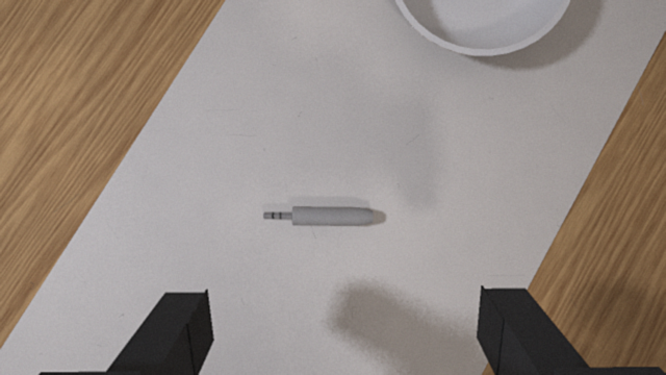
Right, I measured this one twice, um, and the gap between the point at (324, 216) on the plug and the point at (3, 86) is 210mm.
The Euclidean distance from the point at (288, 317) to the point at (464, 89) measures 165mm.
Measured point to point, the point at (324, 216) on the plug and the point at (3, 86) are 210mm apart.
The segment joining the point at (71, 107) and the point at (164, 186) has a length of 76mm.
